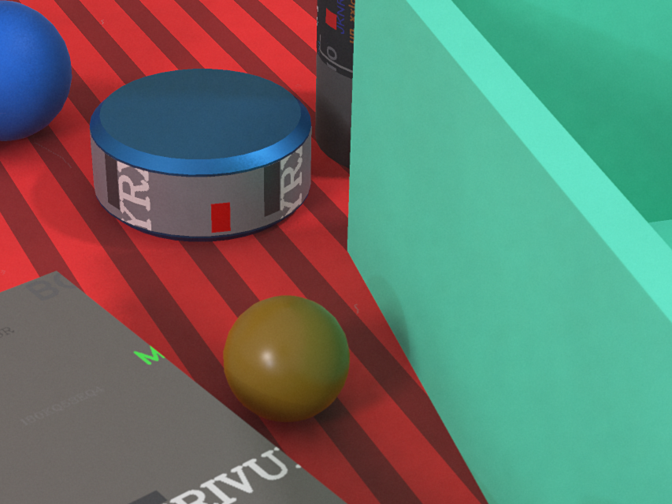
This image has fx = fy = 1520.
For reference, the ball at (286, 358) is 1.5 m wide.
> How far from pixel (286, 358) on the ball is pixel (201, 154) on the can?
5 inches
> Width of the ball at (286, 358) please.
1.5 m can't be right. It looks like about 1.5 inches.
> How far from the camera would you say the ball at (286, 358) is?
18.1 inches
